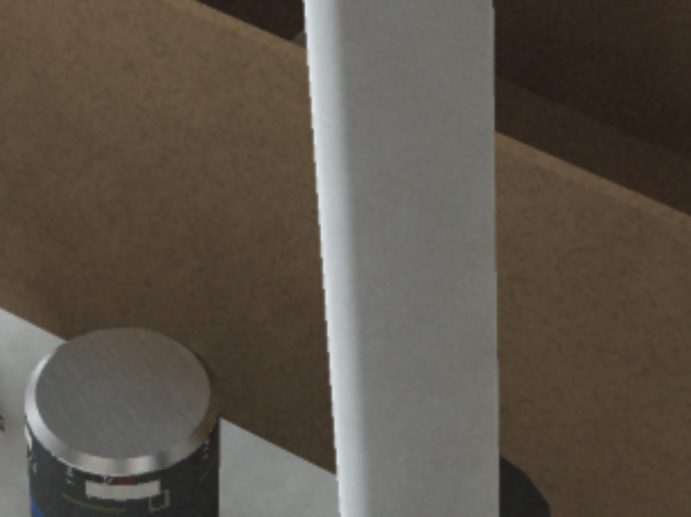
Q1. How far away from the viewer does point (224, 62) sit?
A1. Around 104 centimetres

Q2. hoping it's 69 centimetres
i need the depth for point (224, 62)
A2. Around 104 centimetres

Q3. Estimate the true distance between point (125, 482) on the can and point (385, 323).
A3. Around 27 centimetres

